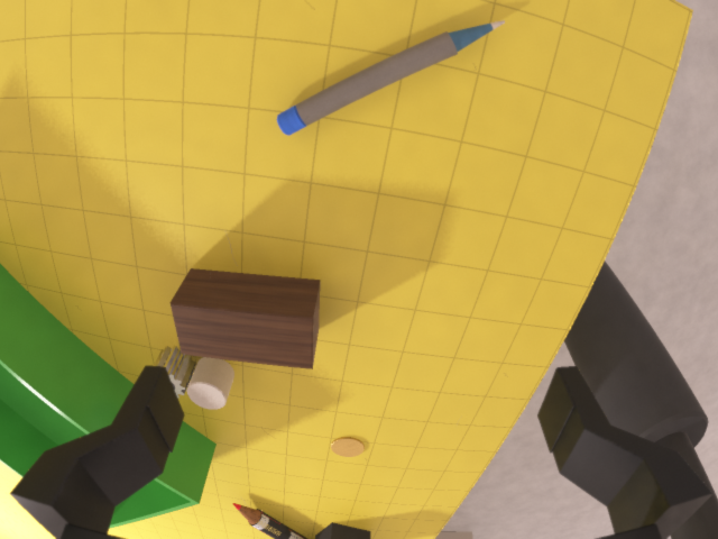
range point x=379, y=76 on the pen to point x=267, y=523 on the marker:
39 centimeters
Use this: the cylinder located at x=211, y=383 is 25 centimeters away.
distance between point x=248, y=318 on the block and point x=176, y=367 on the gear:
8 centimeters
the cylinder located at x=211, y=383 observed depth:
25 centimeters
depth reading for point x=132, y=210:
21 centimeters
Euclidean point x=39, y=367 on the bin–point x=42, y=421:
16 centimeters
